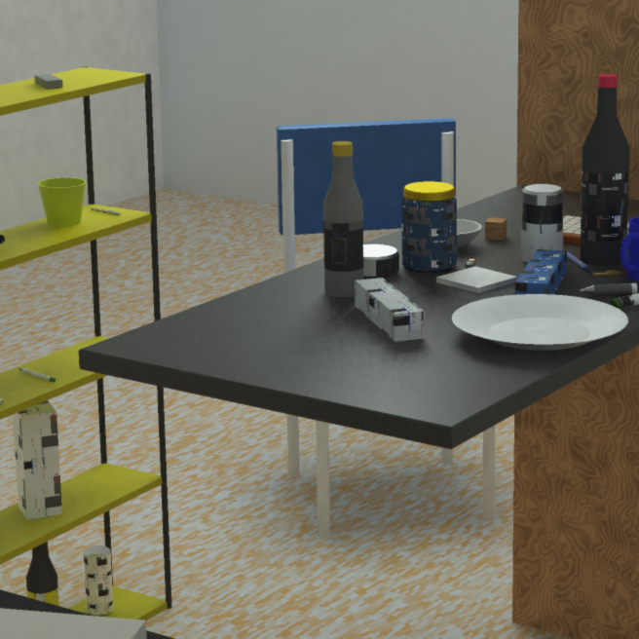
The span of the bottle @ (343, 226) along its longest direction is 0.8 ft.
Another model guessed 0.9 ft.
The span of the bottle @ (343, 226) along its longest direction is 0.8 ft.
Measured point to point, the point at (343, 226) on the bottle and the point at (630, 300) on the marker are 1.5 ft apart.
